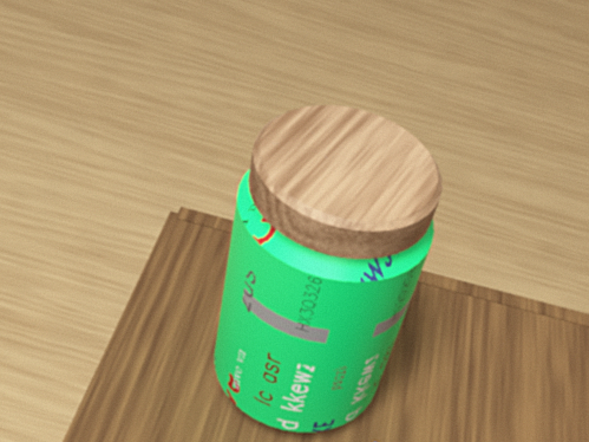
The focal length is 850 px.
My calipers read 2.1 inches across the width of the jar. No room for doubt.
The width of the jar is 2.1 inches.
